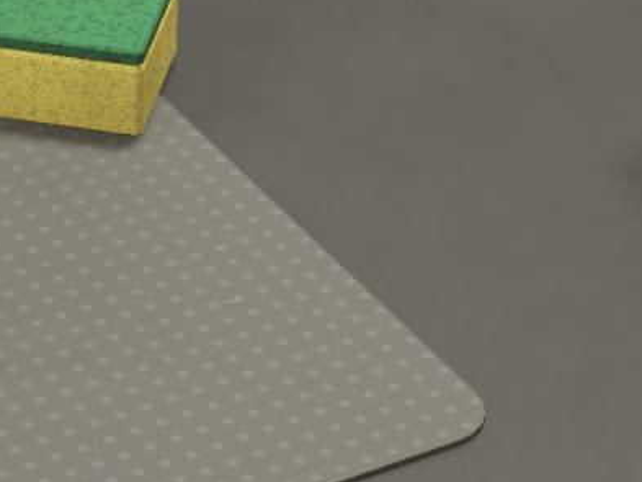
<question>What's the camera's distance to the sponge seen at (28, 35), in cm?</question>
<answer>Around 121.1cm.</answer>
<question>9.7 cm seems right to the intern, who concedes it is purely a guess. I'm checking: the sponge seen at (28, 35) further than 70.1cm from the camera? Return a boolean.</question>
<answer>True</answer>
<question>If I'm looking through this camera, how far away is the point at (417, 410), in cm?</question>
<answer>Around 110.8cm.</answer>
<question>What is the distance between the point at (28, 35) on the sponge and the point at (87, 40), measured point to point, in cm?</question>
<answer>Around 2cm.</answer>
